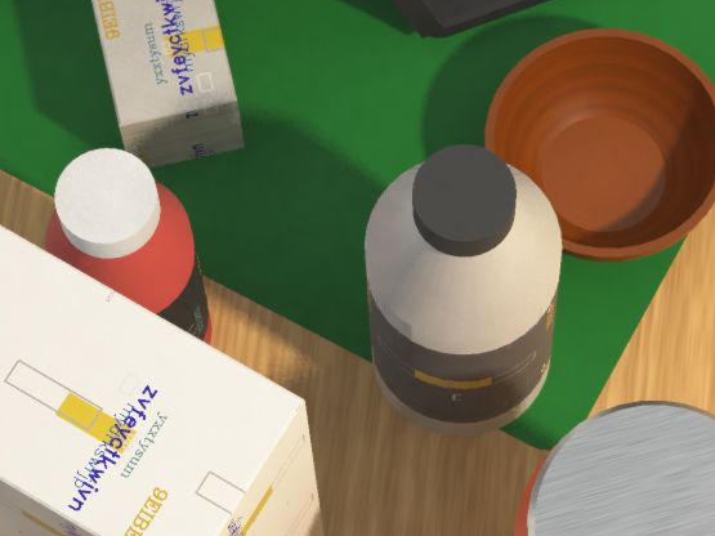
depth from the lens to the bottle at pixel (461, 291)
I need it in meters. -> 0.894
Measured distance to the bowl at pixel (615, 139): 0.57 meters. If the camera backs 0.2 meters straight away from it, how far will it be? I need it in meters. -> 0.77
